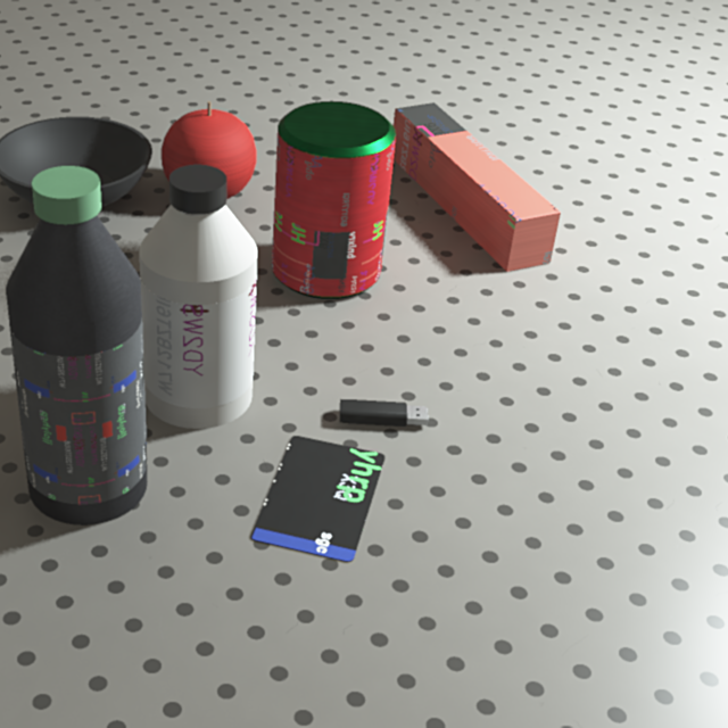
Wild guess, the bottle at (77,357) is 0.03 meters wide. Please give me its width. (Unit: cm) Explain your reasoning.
Distance ≈ 57.7 cm
Opposite edges: (12, 348), (142, 342)
Size in pixels = sqrt((142 - 12)^2 + (348 - 342)^2) = 130 px
Focal length ≈ 1210 px
Real size = distance * size in pixels / focal length = 57.7 * 130 / 1210 = 6.2 cm
